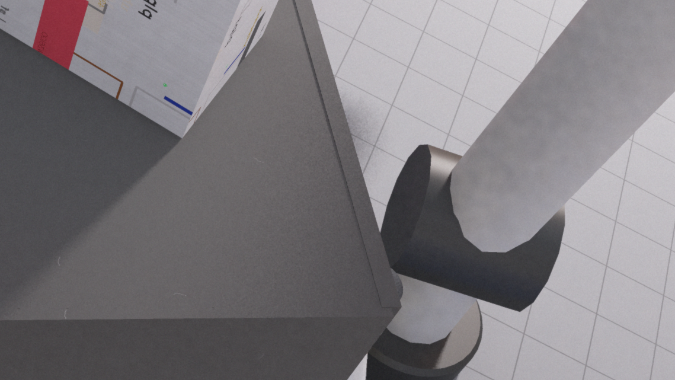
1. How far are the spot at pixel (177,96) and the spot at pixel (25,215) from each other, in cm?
6.7
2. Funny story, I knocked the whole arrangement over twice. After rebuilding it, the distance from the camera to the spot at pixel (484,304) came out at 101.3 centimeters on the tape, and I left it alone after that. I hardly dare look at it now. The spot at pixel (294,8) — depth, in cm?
50.5
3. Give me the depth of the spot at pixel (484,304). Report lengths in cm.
101.3
